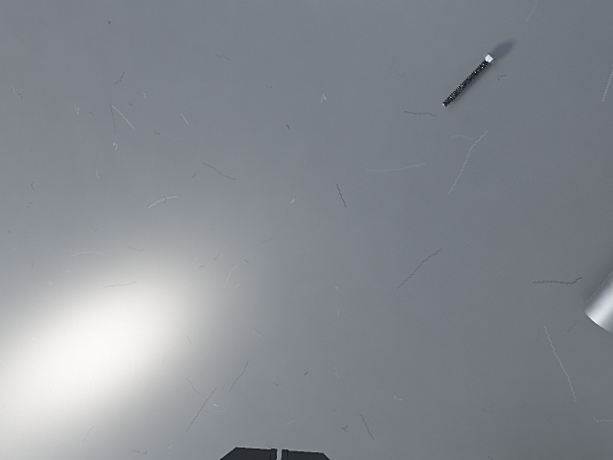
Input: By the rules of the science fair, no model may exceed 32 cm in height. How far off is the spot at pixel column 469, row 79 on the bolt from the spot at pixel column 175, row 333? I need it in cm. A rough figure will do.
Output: 25
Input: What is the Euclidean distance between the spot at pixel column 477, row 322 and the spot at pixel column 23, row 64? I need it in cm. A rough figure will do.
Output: 33
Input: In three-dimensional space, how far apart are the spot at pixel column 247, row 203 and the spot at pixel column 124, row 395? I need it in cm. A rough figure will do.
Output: 22
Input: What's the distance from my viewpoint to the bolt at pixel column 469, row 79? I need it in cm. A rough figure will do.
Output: 21
